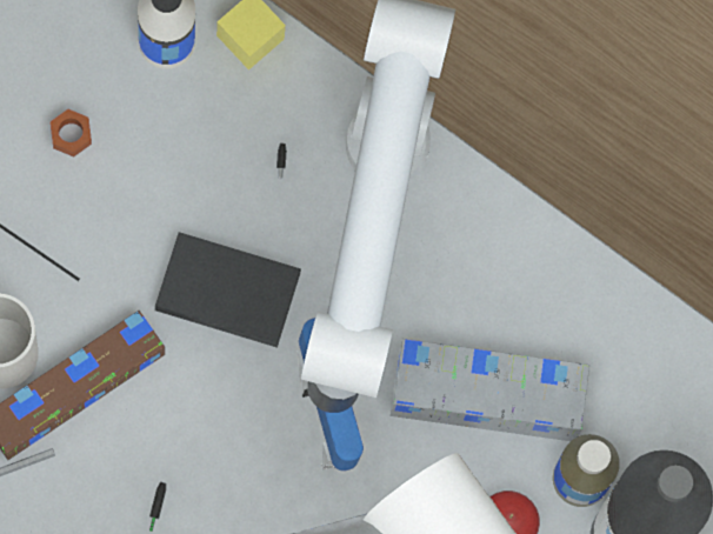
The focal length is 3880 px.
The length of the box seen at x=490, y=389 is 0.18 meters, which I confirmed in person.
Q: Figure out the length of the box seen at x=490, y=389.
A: 0.18 meters
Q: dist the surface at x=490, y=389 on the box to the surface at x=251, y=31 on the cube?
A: 0.42 meters
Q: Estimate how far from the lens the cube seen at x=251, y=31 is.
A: 3.78 meters
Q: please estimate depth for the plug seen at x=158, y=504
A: 3.73 meters
